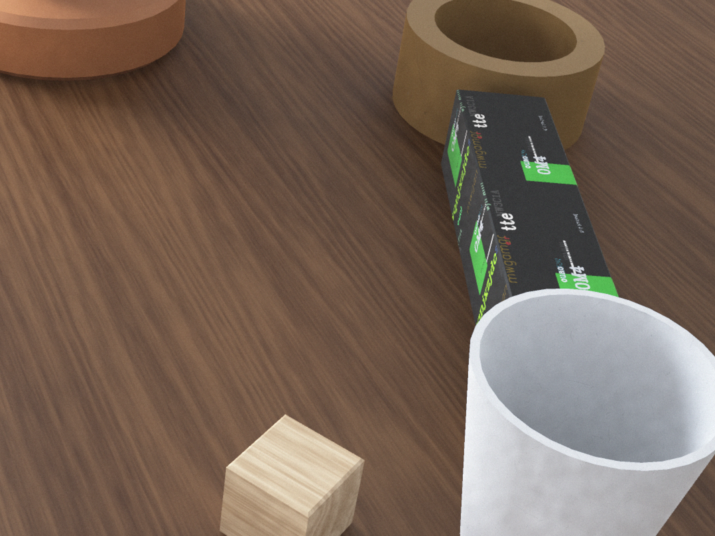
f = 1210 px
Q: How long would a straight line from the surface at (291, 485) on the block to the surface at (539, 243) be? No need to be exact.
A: 16 cm.
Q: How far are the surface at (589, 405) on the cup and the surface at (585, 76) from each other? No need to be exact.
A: 25 cm.
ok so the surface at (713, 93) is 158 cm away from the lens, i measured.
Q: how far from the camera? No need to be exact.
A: 158 cm.
